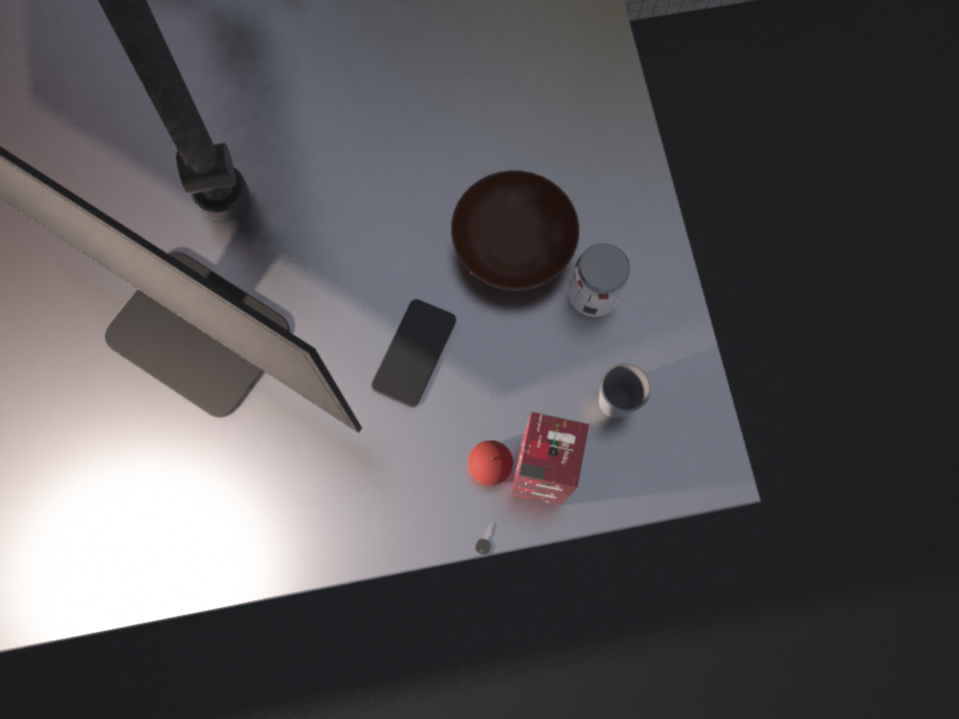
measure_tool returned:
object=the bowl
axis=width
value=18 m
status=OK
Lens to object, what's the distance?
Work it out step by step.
18 m can't be right, so I'll go by the picture.
Real span ≈ 18.0 cm
Endpoints: (471, 186), (559, 274)
Apparent span = √((559 - 471)² + (274 - 186)²) = 124 px
Focal length ≈ 900 px
Depth = focal length × real span / apparent span = 900 × 18.0 / 124 = 130.6 cm
